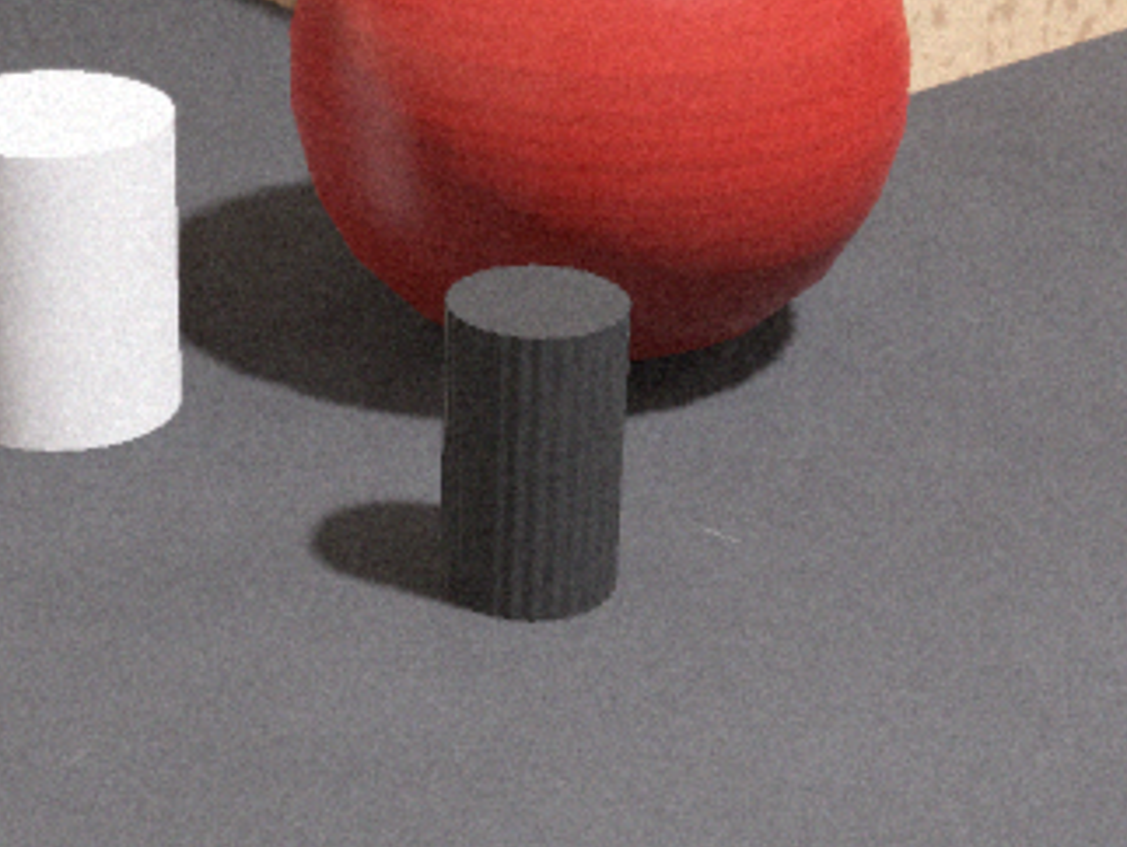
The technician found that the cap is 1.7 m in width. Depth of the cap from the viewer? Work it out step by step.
1.7 m can't be right, so I'll go by the picture.
Real size ≈ 1.7 cm
Opposite edges: (441, 441), (620, 446)
Size in the image = sqrt((620 - 441)^2 + (446 - 441)^2) = 179 px
Focal length ≈ 3060 px
Distance = focal length * real size / size in the image = 3060 * 1.7 / 179 = 29.1 cm
